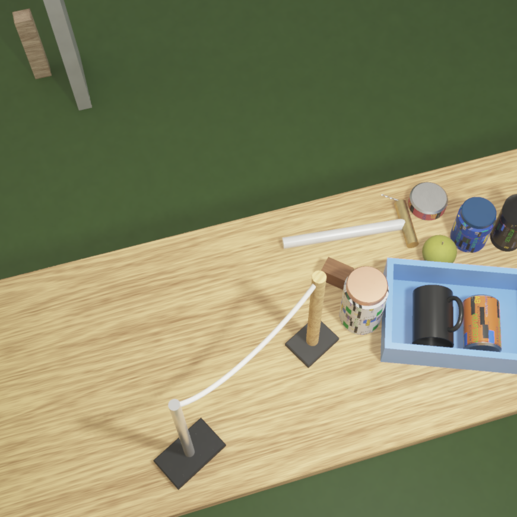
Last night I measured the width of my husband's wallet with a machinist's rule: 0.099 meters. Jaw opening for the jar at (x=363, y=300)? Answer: 0.08 meters
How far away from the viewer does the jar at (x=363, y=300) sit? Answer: 1.58 meters
